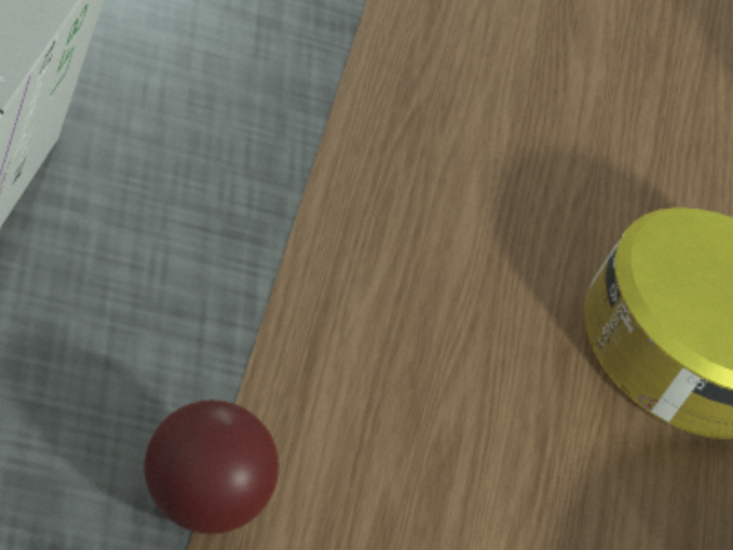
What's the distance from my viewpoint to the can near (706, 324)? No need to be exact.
69 centimeters
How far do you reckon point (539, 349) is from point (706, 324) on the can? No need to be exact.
6 centimeters
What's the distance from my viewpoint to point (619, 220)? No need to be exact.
77 centimeters
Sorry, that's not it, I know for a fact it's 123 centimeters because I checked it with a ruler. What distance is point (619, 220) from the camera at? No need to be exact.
123 centimeters
